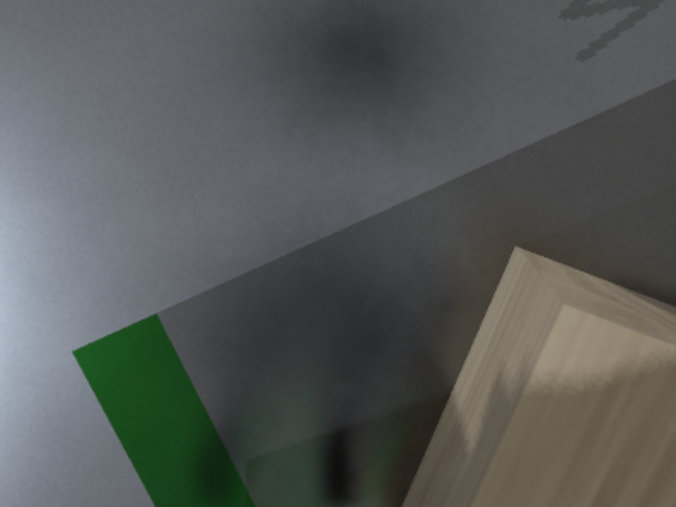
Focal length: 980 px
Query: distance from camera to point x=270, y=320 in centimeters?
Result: Approximately 17.3 cm.
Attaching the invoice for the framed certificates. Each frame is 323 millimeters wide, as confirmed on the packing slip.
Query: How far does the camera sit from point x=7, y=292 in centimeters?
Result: Approximately 17.3 cm.
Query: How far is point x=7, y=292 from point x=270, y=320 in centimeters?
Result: Approximately 4.7 cm.
